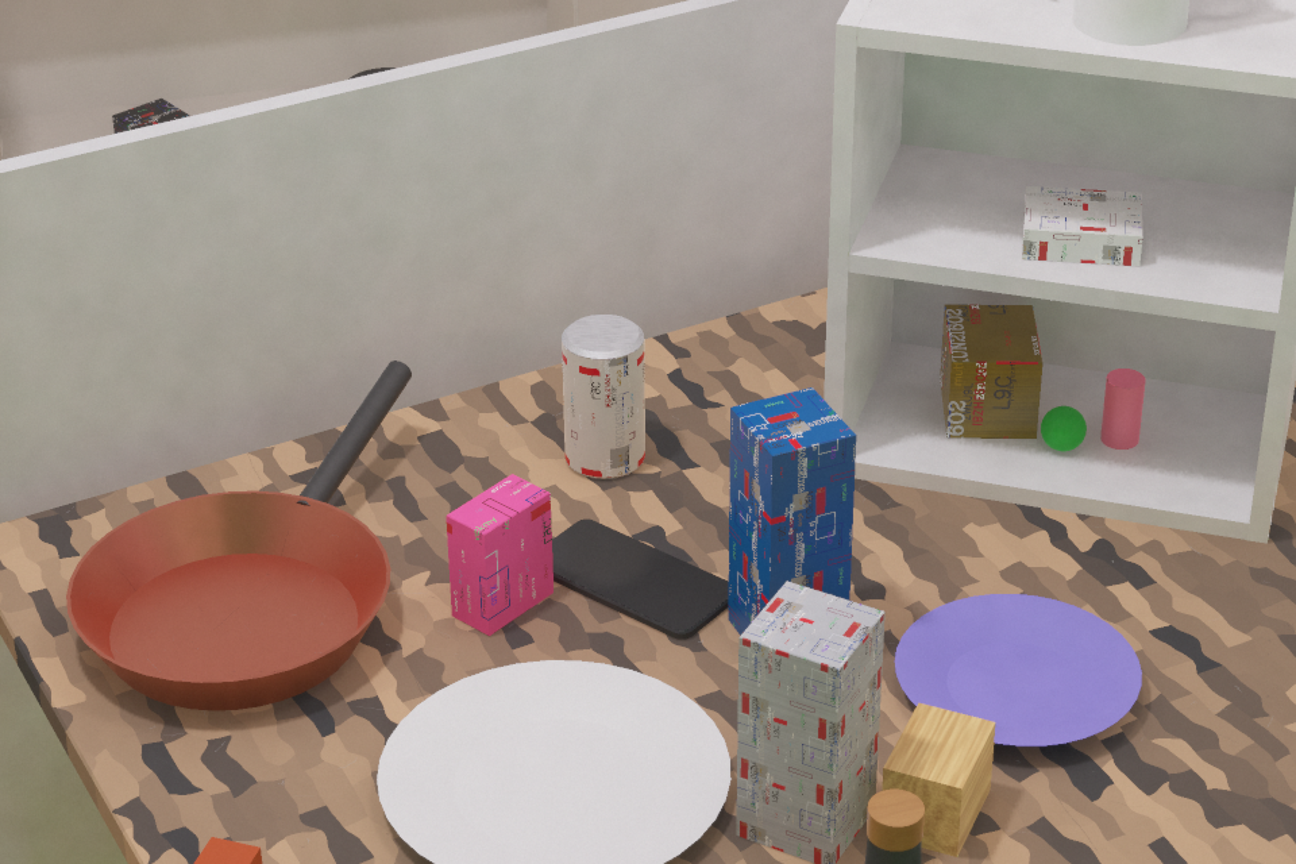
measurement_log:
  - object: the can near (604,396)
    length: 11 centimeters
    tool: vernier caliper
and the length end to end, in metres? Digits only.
0.11
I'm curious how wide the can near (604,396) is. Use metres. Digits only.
0.05
